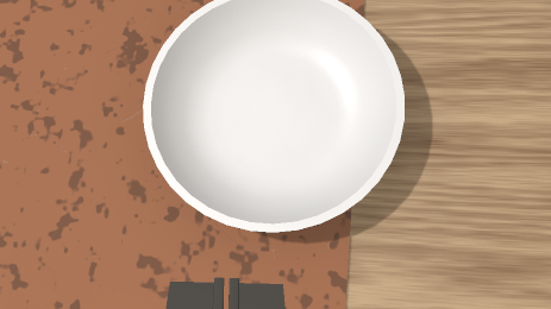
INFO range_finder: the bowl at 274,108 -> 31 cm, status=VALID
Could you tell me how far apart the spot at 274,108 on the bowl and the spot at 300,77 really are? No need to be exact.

As the crow flies, the spot at 274,108 on the bowl to the spot at 300,77 is 2 cm.

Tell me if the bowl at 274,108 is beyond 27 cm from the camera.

yes

